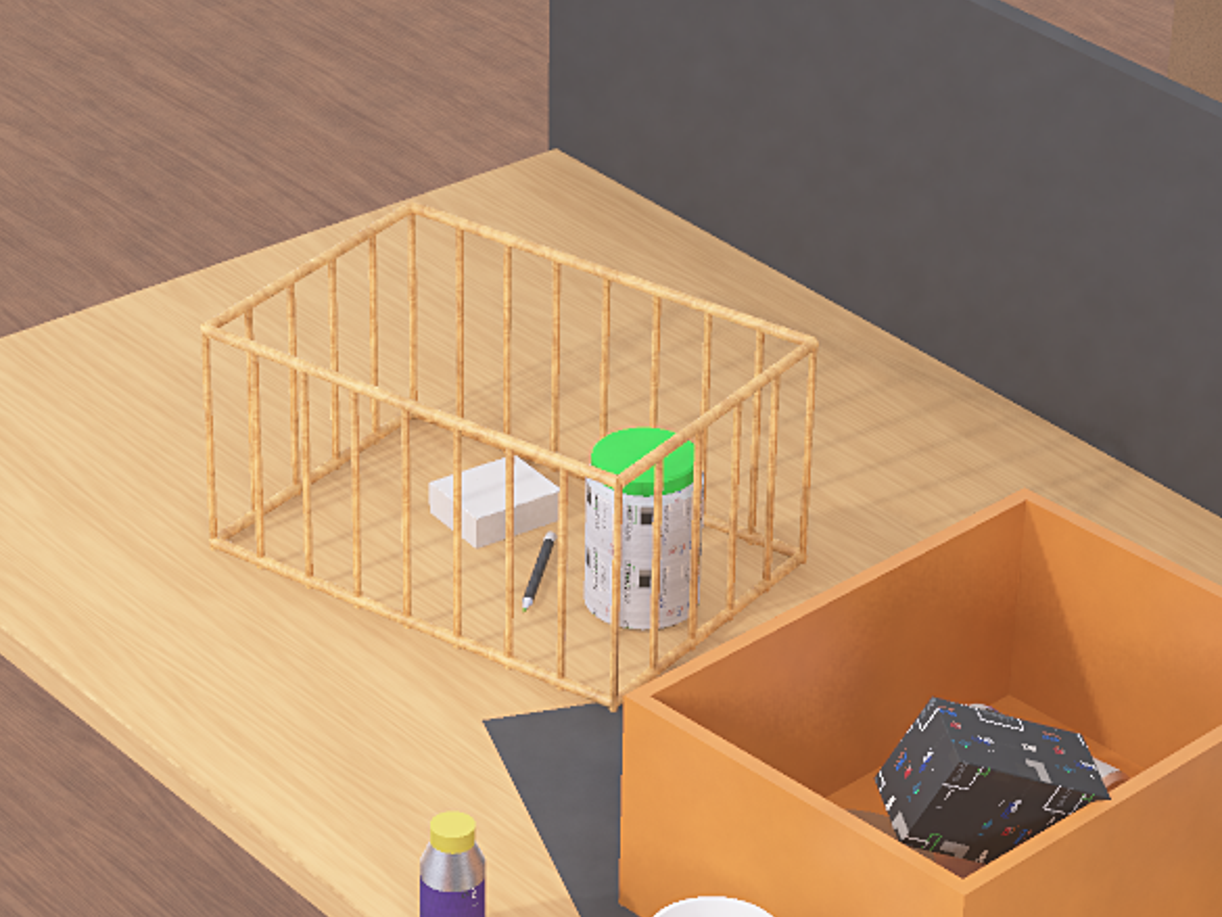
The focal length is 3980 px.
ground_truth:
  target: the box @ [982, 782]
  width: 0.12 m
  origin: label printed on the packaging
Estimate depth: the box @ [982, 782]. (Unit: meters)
2.41
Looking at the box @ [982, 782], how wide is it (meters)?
0.12
